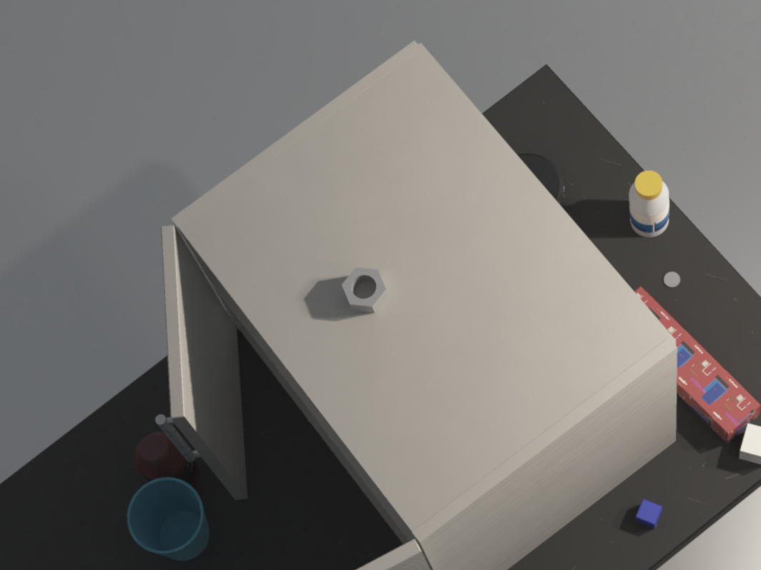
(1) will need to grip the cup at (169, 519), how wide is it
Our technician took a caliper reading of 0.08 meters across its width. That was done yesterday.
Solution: 0.08 meters
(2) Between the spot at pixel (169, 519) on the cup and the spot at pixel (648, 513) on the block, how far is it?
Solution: approximately 0.47 meters
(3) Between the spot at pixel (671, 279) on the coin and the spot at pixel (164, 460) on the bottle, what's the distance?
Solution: approximately 0.53 meters
